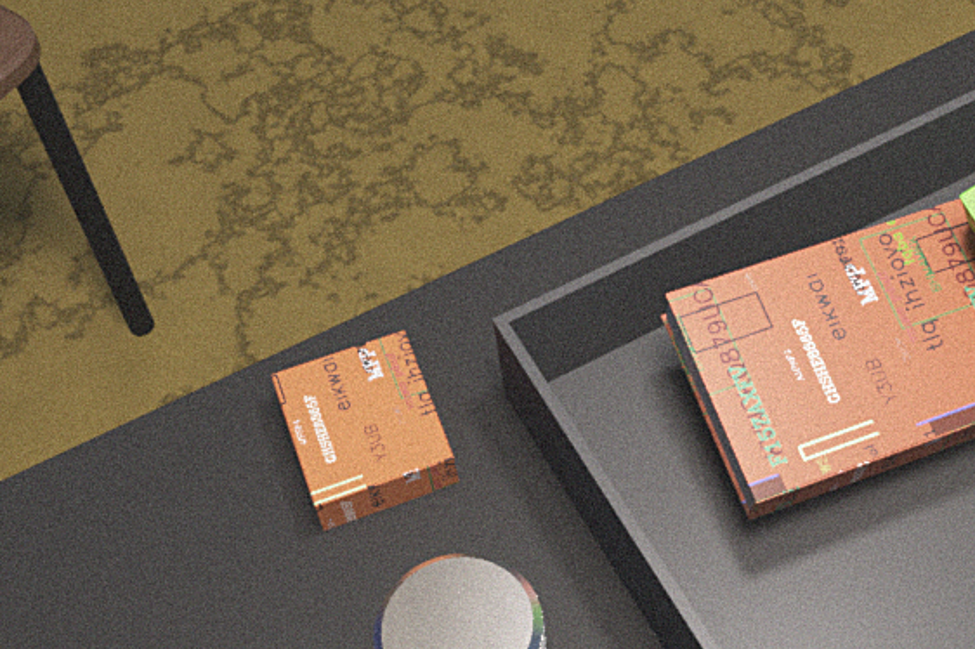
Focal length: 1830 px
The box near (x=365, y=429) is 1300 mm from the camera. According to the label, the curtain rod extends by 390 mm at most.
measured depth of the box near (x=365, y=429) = 1300 mm
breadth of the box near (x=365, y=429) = 99 mm
